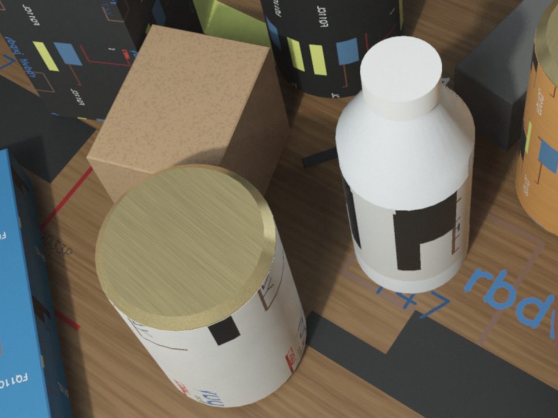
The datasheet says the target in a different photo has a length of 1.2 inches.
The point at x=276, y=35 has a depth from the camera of 19.9 inches.
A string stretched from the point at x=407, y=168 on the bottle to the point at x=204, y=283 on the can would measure 3.6 inches.
